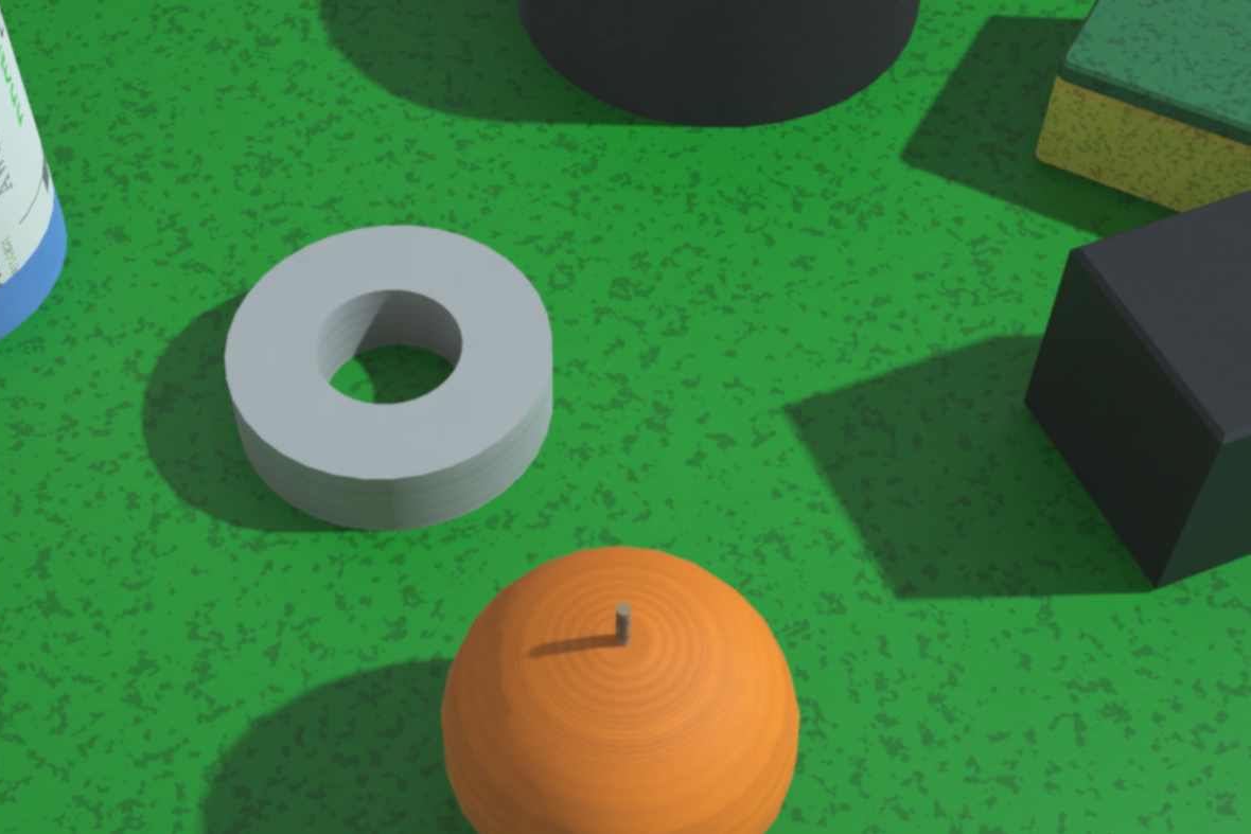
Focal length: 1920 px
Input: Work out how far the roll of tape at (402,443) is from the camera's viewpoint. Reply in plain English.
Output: Estimated at 0.397 meters.
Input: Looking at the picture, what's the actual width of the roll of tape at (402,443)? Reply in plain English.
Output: 0.069 meters wide.
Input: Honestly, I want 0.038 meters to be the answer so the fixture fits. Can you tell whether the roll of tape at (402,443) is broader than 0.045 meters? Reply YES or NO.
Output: YES
